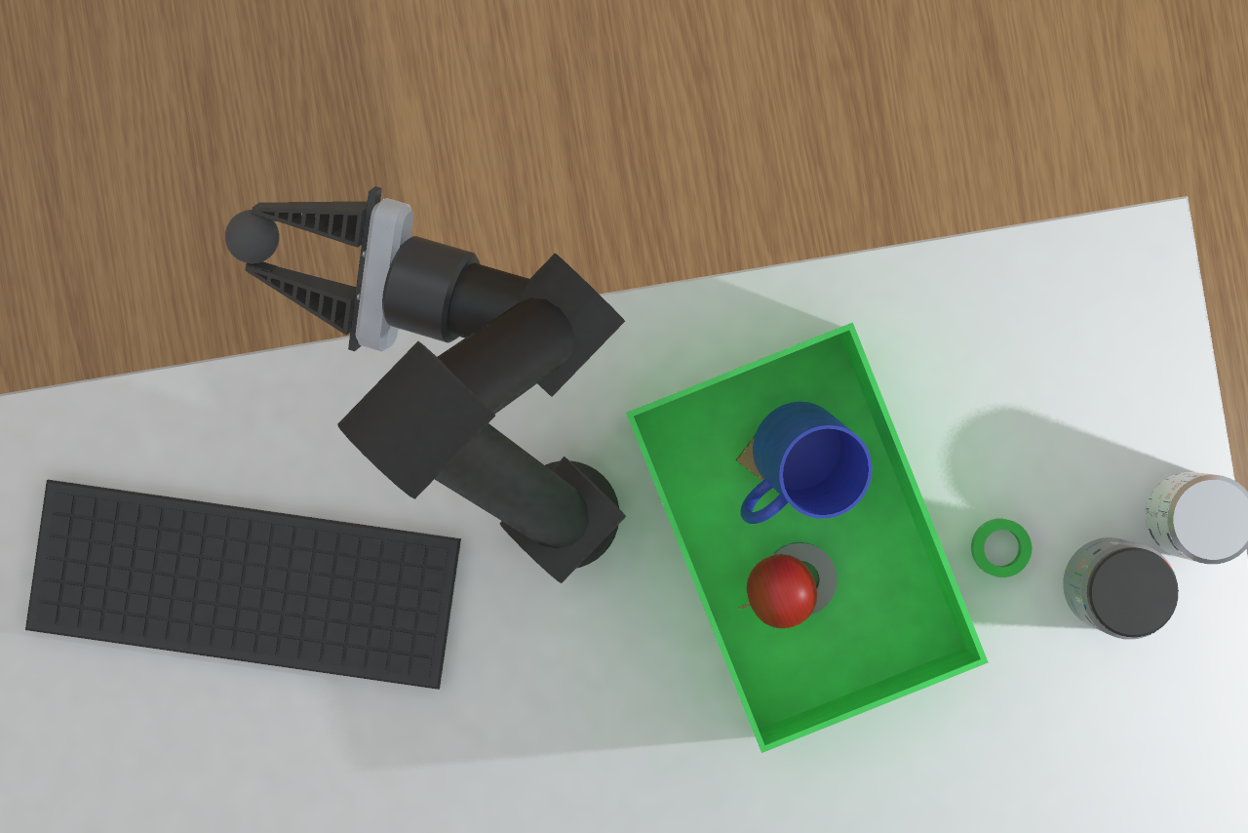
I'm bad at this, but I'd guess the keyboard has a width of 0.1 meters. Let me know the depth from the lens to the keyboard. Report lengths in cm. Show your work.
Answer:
Actual size ≈ 13.0 cm
Edges: (232, 659), (253, 509)
Size in the image = √((253 - 232)² + (659 - 509)²) = 151 px
Focal length ≈ 2910 px
Distance from the camera = focal length · actual size / size in the image = 2910 · 13.0 / 151 = 250.5 cm
